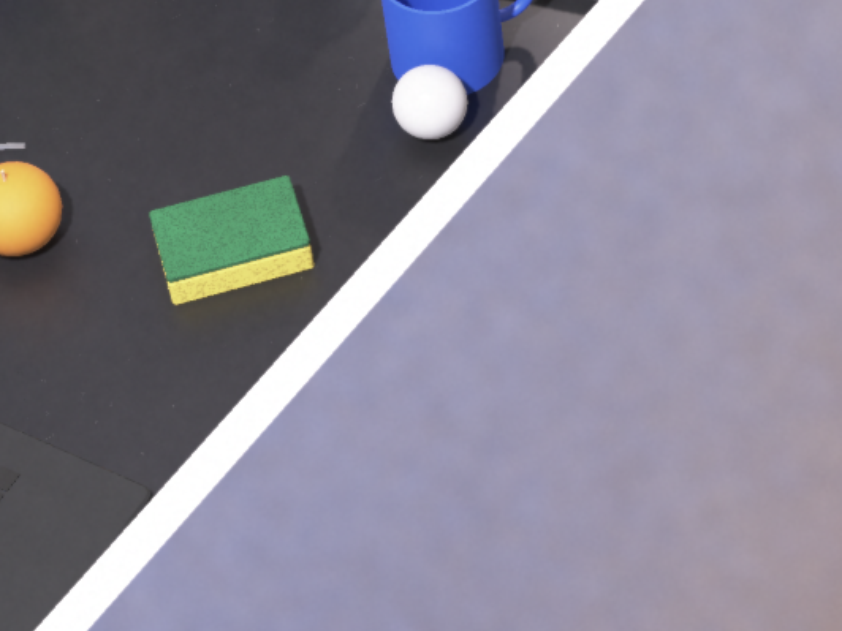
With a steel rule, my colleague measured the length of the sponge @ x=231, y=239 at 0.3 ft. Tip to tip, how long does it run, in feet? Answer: 0.3 ft.
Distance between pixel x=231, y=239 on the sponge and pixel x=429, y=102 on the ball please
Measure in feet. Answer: 0.5 ft.
